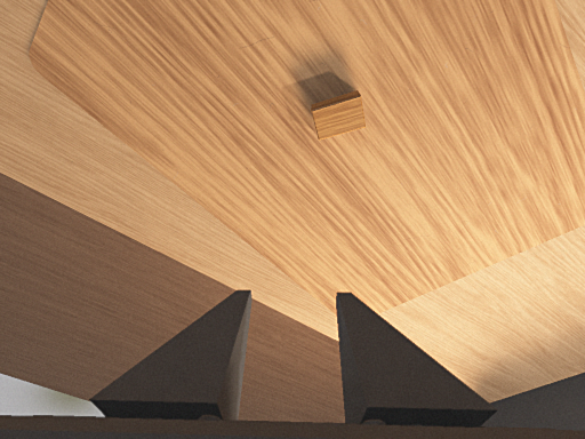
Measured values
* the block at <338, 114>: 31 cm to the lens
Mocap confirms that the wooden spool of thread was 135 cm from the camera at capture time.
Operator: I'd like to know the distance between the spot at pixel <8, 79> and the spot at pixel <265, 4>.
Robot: 36 cm
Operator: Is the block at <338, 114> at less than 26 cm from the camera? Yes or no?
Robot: no
